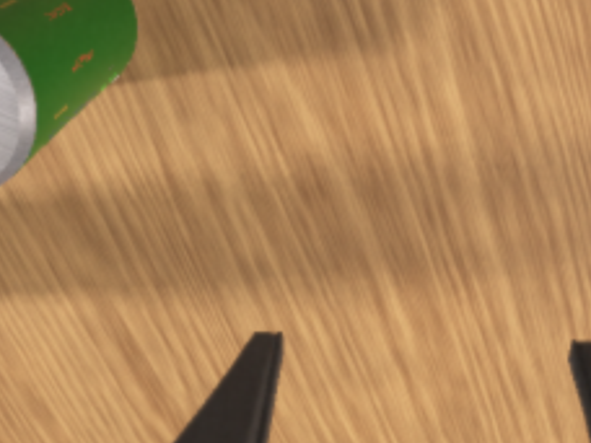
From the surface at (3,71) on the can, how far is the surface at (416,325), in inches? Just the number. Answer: 9.9
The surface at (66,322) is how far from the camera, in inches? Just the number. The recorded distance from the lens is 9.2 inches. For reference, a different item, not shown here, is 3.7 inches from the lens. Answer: 9.2
